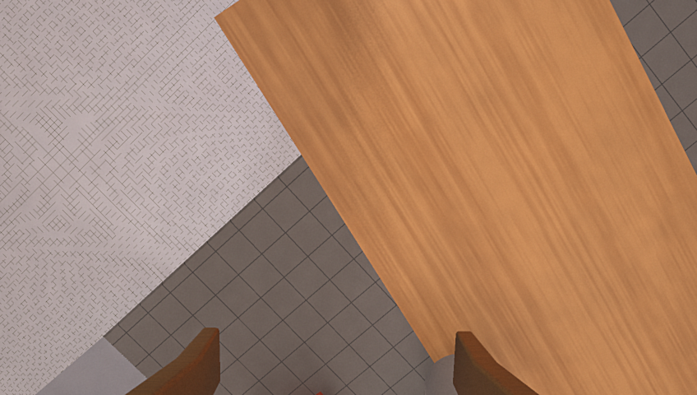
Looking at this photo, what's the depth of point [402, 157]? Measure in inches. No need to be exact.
Around 13 inches.
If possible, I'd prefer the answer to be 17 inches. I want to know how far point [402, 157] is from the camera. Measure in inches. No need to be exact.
I'd estimate 13 inches.
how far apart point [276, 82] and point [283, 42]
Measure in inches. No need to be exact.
~1 inch
